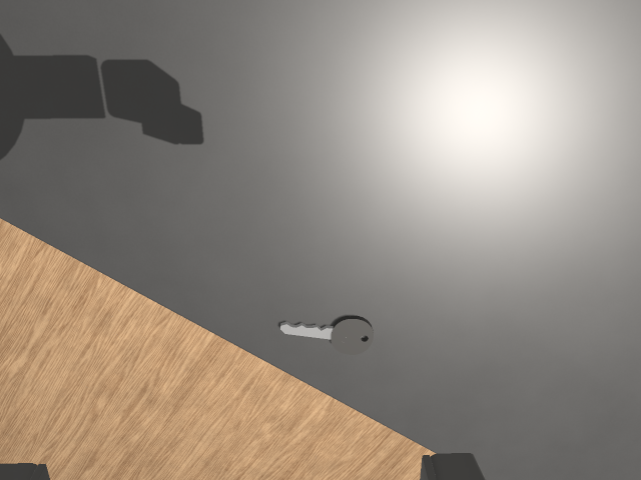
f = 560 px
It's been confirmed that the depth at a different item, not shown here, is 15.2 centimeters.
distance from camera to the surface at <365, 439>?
147.8 centimeters.

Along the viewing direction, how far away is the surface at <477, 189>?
27.5 centimeters.

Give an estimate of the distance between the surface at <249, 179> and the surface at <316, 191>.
3.3 centimeters.

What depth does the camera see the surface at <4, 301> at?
127.3 centimeters.

